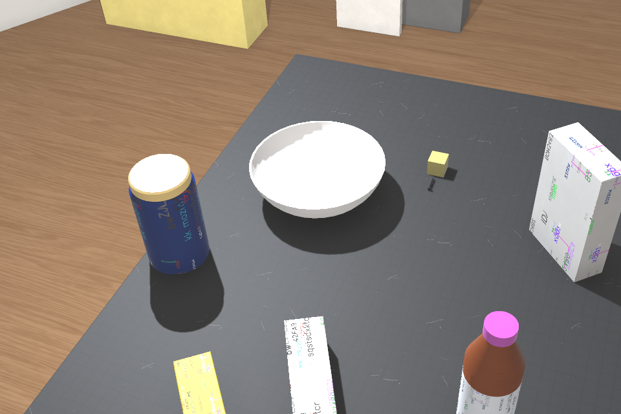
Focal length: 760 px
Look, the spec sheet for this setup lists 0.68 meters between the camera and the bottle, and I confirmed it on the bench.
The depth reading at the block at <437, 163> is 1.066 meters.
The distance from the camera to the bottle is 0.68 meters.
